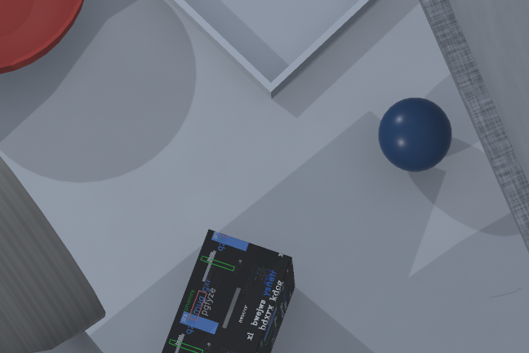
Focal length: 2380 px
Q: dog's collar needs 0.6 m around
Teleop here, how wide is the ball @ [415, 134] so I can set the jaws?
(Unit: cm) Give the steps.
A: Depth ≈ 181.1 cm
Endpoints: (379, 134), (451, 134)
Size in the image = 451 - 379 = 72 px
True size = depth · size in the image / focal length = 181.1 · 72 / 2380 = 5.5 cm
